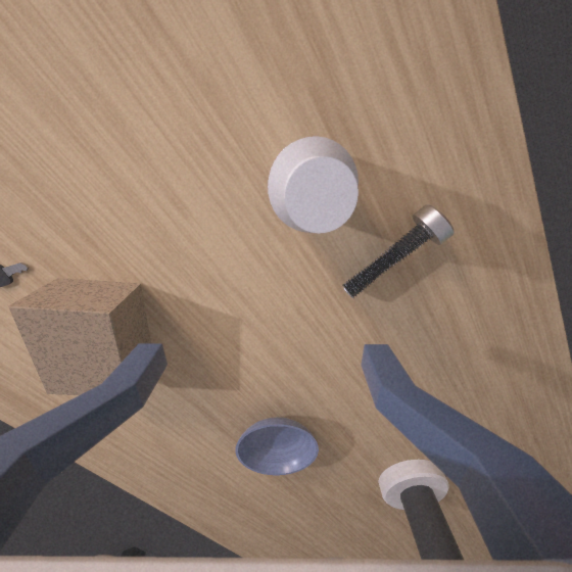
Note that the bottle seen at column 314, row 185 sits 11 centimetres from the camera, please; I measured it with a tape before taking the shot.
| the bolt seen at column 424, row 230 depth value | 20 centimetres. |
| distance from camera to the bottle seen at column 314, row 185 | 11 centimetres. |
